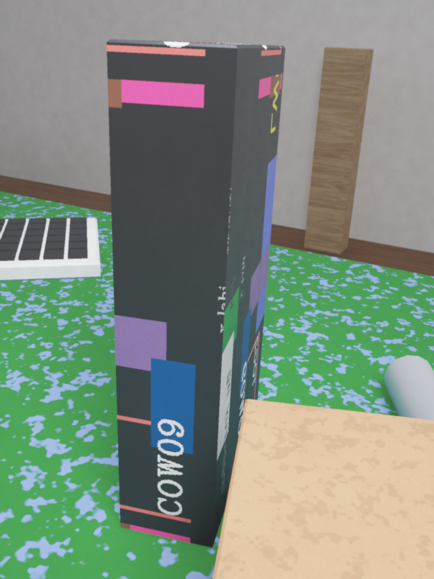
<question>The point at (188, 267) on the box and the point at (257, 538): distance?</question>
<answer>0.086m</answer>
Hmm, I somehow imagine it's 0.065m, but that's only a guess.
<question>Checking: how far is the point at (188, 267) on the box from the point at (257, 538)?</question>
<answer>0.086m</answer>
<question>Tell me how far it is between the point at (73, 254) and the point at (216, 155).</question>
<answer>0.331m</answer>
